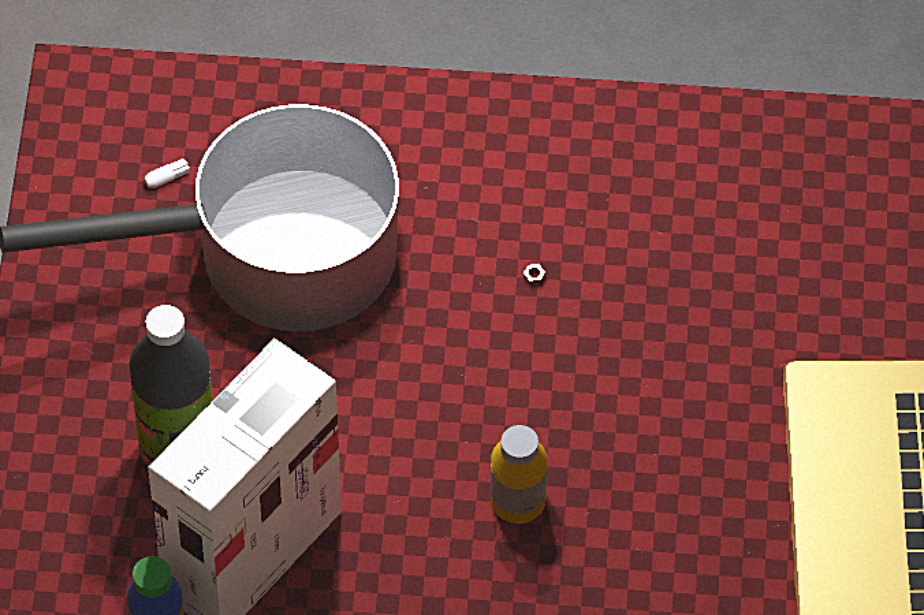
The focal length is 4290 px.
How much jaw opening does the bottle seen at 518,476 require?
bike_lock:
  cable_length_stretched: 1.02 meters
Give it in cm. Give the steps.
Depth ~ 348.0 cm
Edge pixels: (491, 474), (546, 474)
Apparent size = 546 - 491 = 55 px
Actual size = depth * apparent size / focal length = 348.0 * 55 / 4290 = 4.5 cm
